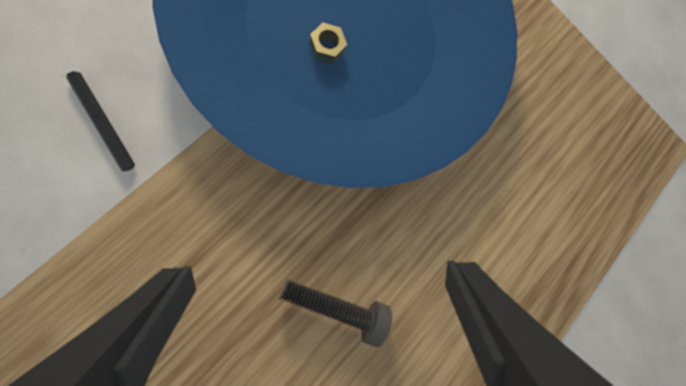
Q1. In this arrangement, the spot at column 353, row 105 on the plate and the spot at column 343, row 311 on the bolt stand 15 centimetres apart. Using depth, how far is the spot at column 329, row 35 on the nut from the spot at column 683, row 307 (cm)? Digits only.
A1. 37.9

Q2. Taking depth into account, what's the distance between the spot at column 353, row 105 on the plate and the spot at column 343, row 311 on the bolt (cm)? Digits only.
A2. 15

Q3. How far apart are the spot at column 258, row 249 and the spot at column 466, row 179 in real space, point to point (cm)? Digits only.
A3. 17.1

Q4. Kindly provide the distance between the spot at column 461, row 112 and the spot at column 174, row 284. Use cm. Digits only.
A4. 23

